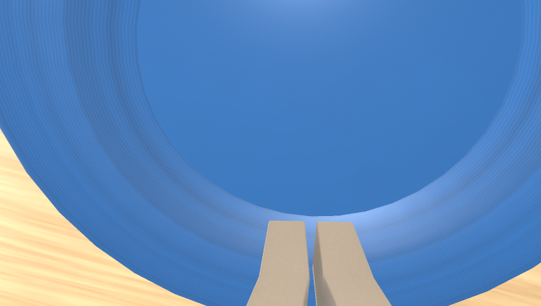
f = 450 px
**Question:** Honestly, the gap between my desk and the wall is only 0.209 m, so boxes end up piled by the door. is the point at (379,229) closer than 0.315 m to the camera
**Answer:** Yes.

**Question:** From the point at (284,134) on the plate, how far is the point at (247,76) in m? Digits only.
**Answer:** 0.028

